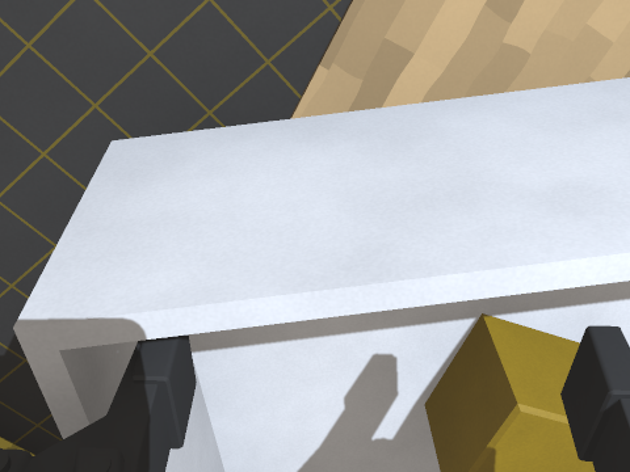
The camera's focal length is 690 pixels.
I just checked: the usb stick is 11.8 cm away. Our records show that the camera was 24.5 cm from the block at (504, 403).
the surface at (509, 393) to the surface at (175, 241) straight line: 13.5 cm
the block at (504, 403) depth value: 24.5 cm
